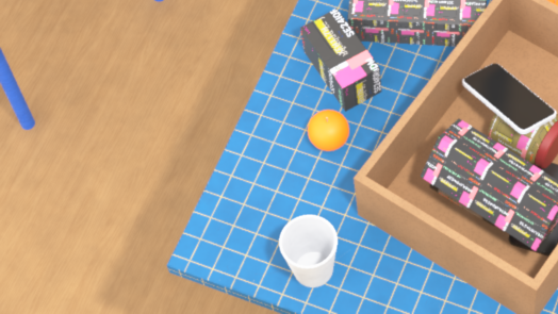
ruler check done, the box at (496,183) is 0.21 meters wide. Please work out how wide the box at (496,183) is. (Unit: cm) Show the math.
True size = 21.0 cm (as stated)
No estimate is needed, so the answer is 21.0 cm.
